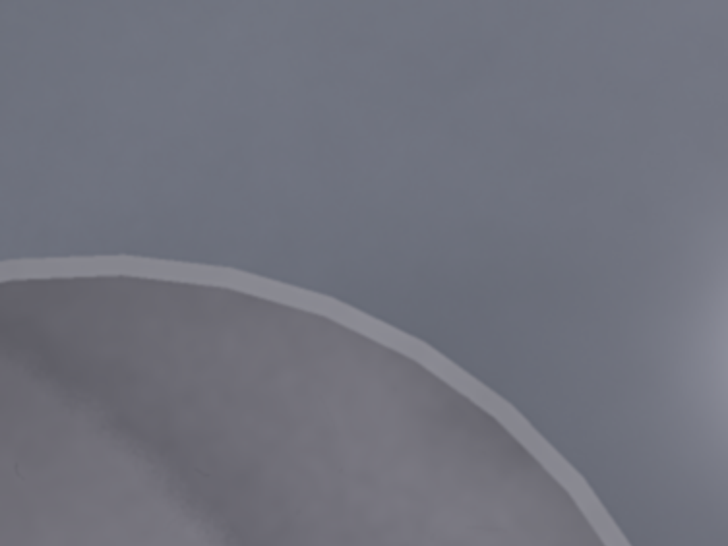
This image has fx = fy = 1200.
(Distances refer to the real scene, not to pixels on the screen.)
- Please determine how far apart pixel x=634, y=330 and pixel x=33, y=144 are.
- 12.6 centimeters
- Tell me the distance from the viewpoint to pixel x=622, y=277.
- 24.4 centimeters
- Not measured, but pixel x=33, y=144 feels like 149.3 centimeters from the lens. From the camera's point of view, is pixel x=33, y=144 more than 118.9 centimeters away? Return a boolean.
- false
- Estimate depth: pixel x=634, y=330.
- 24 centimeters
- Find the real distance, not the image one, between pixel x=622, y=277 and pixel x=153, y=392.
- 9.8 centimeters
